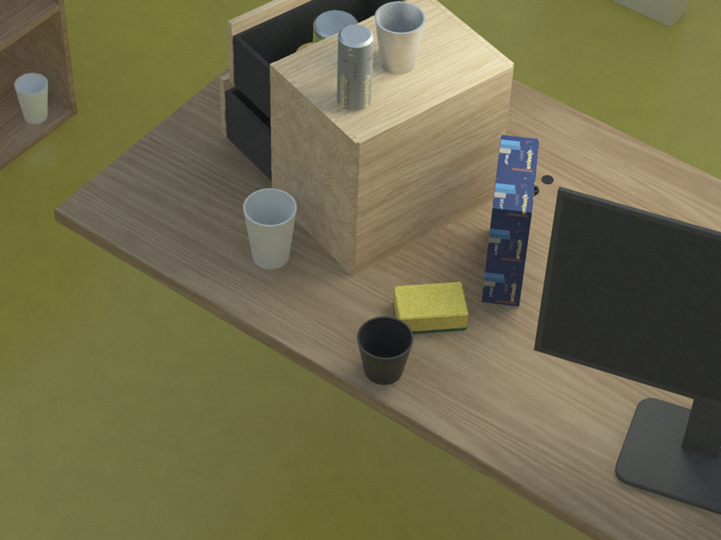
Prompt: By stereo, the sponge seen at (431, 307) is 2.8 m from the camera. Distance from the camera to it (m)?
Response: 2.8 m

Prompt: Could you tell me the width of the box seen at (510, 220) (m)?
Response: 0.06 m

